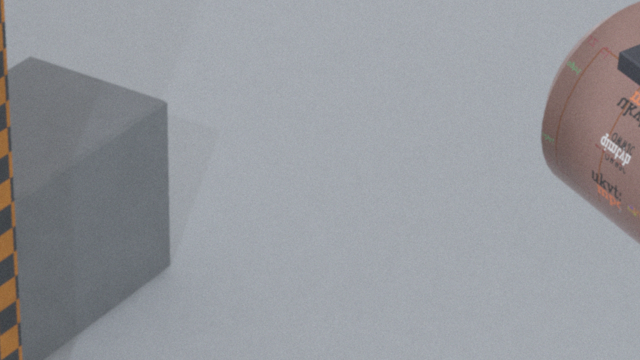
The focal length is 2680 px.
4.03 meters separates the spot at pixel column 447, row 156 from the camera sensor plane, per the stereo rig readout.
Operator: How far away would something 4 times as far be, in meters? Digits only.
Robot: 16.12
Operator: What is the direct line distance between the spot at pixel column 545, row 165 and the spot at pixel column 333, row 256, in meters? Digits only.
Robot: 0.42
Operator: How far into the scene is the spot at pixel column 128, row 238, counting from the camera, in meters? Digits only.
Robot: 3.63
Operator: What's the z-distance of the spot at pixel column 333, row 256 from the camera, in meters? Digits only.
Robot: 3.78
